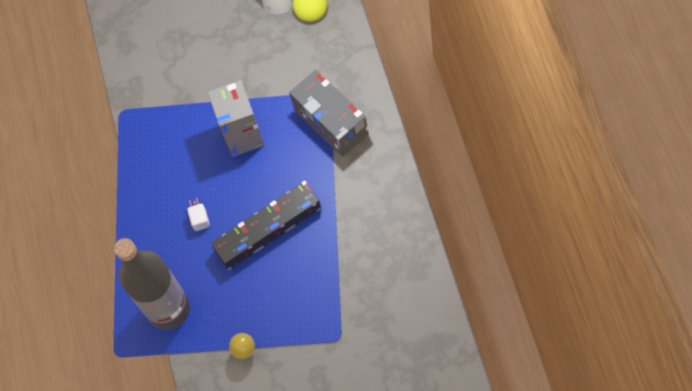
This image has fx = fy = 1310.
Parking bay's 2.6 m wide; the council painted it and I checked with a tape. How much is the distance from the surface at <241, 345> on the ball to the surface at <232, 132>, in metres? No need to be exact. approximately 0.4 m
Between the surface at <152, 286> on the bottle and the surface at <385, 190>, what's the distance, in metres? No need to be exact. approximately 0.5 m
